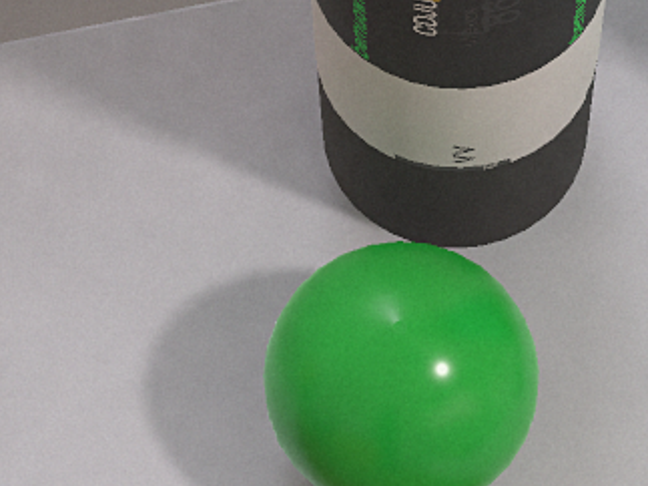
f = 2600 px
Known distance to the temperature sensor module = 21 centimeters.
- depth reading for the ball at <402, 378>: 51 centimeters
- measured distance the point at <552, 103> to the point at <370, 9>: 6 centimeters
